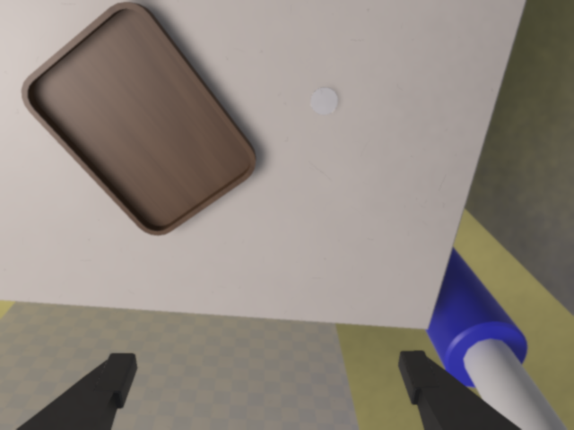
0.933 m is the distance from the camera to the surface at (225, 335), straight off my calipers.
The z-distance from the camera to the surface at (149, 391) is 0.777 m.
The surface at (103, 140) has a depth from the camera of 0.391 m.
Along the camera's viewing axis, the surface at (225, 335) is 0.933 m out.
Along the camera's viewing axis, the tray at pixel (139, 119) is 0.386 m out.
